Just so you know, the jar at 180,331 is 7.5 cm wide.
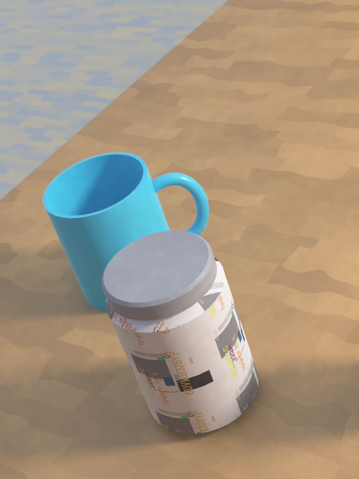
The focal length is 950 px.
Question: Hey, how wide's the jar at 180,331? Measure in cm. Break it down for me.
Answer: Real size ~ 7.5 cm (given)
So the width is 7.5 cm.
